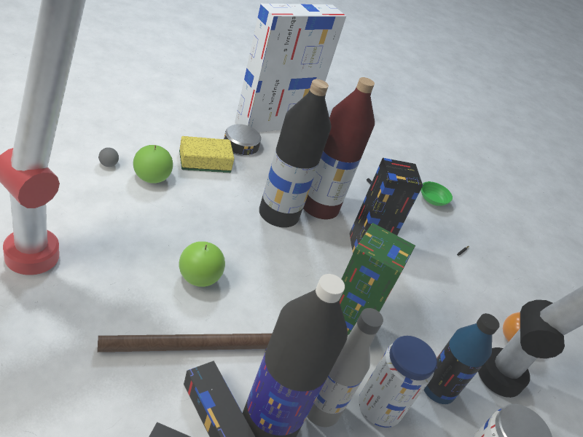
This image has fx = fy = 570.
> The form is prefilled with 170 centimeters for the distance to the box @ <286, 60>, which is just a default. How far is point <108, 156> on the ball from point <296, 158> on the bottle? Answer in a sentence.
The direct distance between point <108, 156> on the ball and point <296, 158> on the bottle works out to 38.9 centimeters.
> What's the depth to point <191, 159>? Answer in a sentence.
Measured from the camera, point <191, 159> is 121 centimeters away.
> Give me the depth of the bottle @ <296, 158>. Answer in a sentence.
The bottle @ <296, 158> sits 105.3 centimeters from the camera.
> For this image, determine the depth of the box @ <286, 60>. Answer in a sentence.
The depth of the box @ <286, 60> is 129.2 centimeters.
